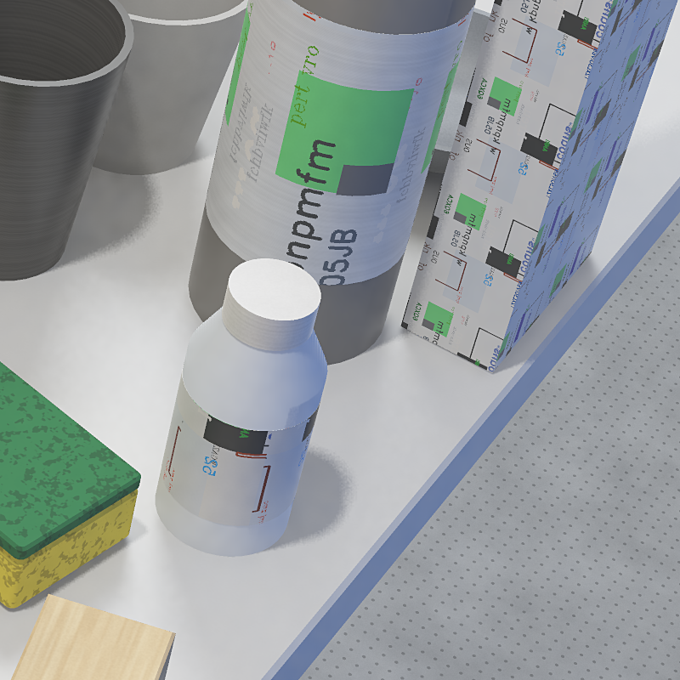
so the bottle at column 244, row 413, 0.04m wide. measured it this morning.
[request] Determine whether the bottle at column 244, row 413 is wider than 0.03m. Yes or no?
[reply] Yes.
